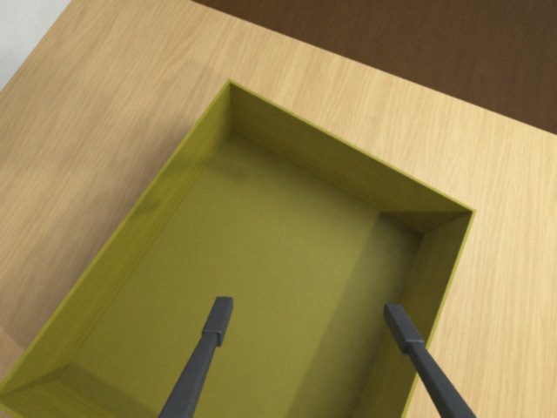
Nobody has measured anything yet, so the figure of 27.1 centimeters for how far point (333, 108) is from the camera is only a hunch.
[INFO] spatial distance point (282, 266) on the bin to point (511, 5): 178.8 centimeters
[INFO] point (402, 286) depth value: 31.9 centimeters
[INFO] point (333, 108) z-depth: 37.6 centimeters
